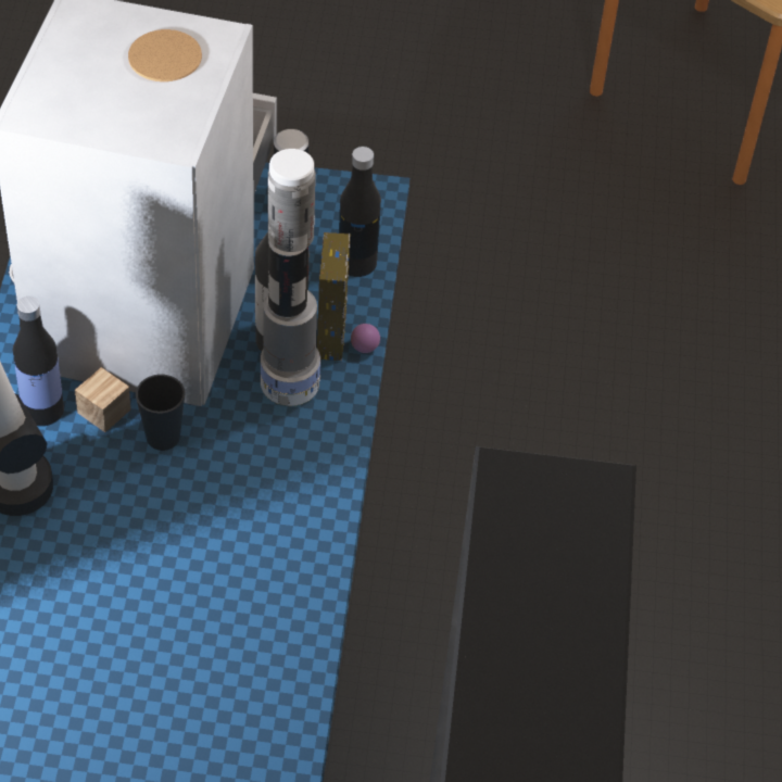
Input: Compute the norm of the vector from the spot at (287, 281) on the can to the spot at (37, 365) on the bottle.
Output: about 1.2 feet
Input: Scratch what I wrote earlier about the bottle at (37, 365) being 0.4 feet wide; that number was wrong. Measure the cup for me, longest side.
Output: about 0.4 feet
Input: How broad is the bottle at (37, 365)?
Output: about 0.2 feet
